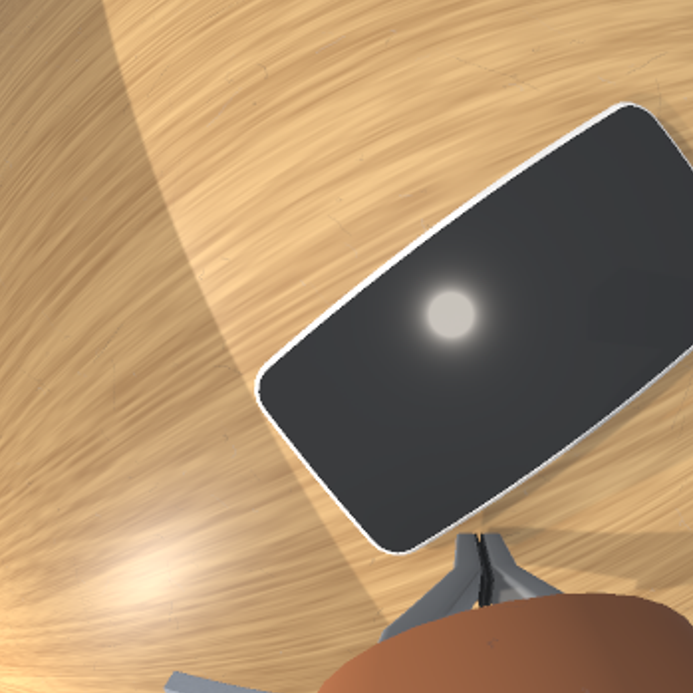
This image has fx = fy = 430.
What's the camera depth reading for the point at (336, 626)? Around 129 millimetres.
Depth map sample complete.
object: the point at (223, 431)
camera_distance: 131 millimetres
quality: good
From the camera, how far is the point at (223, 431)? From what you told me, 131 millimetres.
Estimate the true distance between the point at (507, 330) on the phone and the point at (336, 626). Straight line: 117 millimetres.
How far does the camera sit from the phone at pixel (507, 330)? The depth is 102 millimetres.
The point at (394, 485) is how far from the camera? The depth is 112 millimetres.
